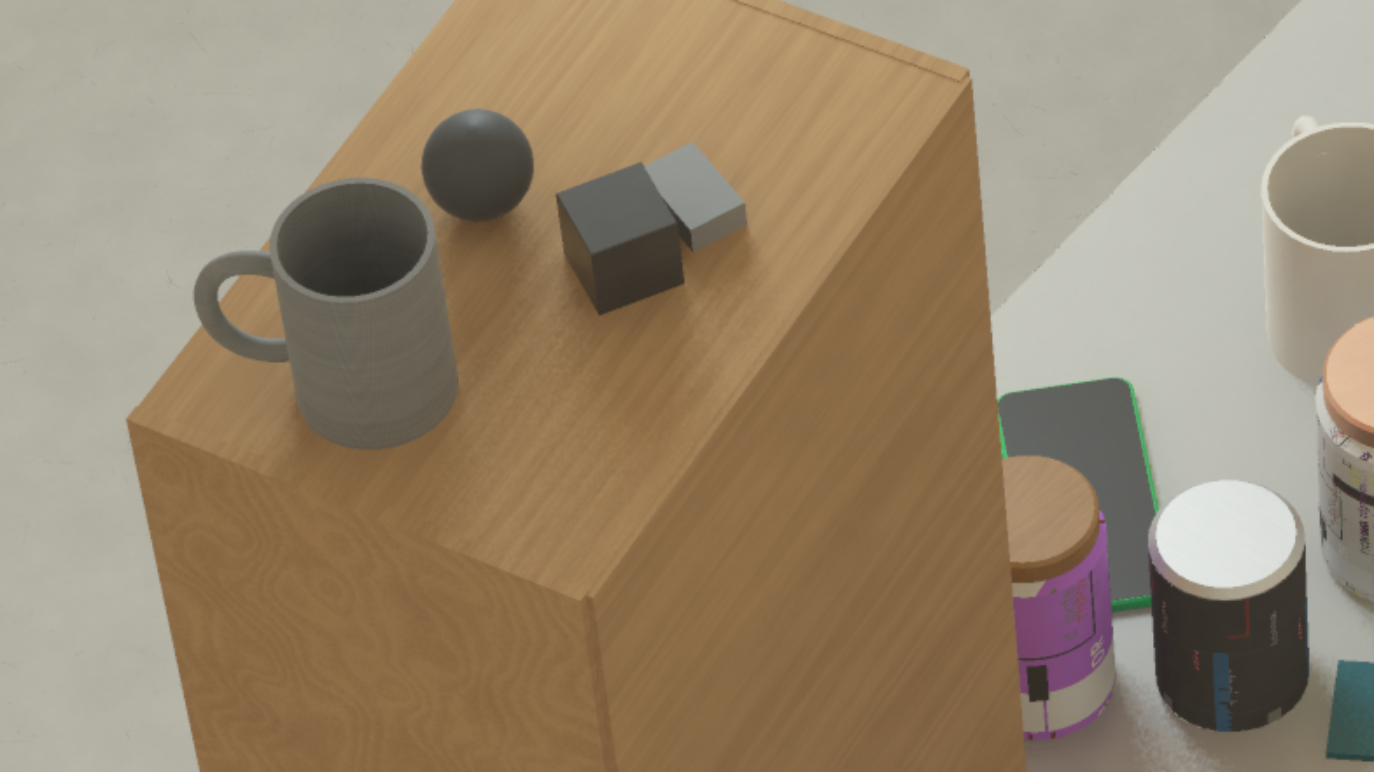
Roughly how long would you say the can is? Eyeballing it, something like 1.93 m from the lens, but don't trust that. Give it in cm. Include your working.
Distance ≈ 384.0 cm
Endpoints: (1224, 480), (1233, 732)
Size in pixels = √((1233 - 1224)² + (732 - 480)²) = 252 px
Focal length ≈ 8030 px
Actual size = distance × size in pixels / focal length = 384.0 × 252 / 8030 = 12.1 cm
